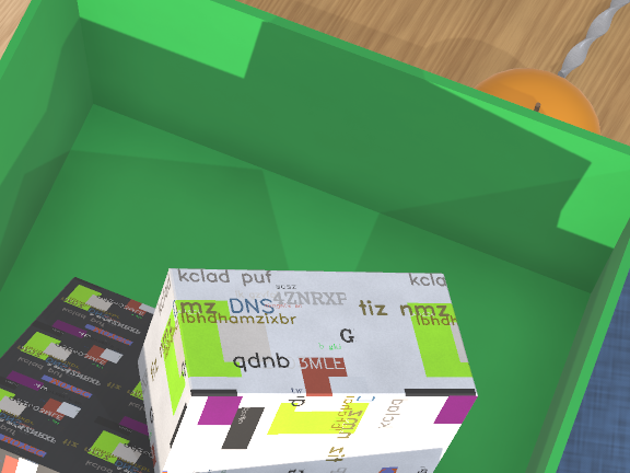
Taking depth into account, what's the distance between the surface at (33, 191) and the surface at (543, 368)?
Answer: 0.28 m.
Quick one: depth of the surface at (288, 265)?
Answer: 1.01 m.
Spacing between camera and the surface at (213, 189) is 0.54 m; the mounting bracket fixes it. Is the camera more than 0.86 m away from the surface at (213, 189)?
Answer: No.
